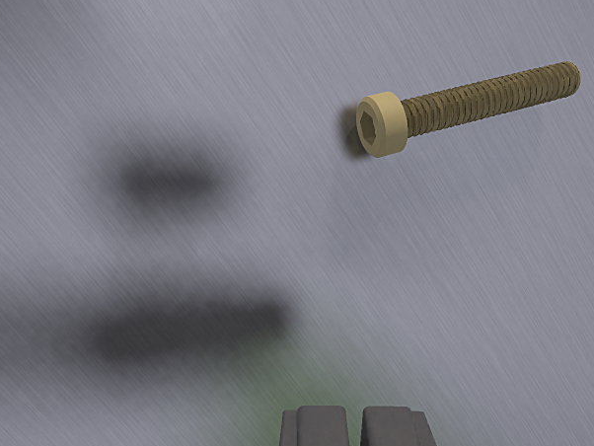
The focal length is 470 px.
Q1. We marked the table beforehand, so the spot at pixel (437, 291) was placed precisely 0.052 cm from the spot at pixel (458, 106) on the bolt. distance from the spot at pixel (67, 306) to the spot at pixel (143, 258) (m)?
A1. 0.02 metres.

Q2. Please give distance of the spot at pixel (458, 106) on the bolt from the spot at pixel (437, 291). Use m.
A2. That 0.052 cm doesn't fit this picture. I'd estimate 0.052 metres.

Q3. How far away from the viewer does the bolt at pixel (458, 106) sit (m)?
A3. 0.119 metres.

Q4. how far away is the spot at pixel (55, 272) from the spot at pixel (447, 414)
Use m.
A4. 0.115 metres.

